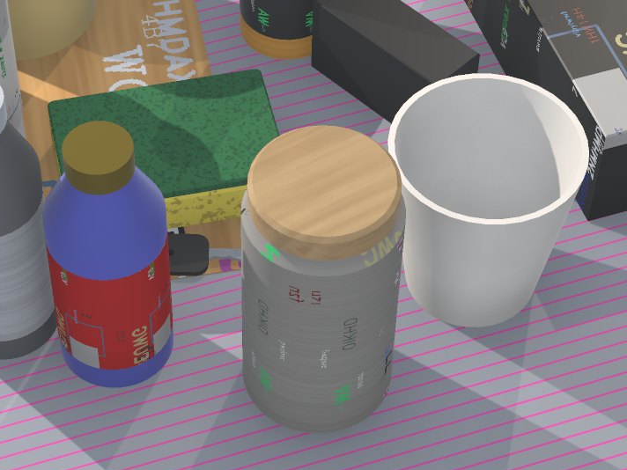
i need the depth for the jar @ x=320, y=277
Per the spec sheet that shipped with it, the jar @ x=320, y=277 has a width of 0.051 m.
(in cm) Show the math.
Real span = 5.1 cm (from the question)
Edges: (241, 279), (399, 279)
Span in the image = 399 - 241 = 158 px
Focal length ≈ 1960 px
Depth = focal length · real span / span in the image = 1960 · 5.1 / 158 = 63.3 cm
